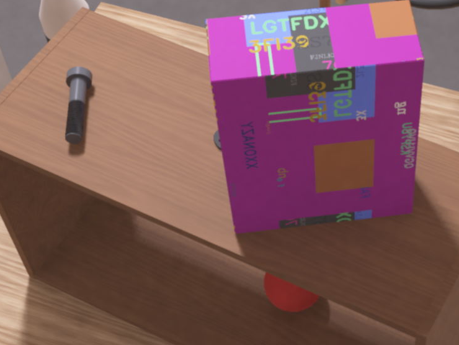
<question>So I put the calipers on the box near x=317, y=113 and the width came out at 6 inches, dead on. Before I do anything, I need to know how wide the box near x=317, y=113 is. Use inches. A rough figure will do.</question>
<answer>6</answer>
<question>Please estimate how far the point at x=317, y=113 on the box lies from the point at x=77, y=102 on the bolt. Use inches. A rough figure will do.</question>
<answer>11</answer>
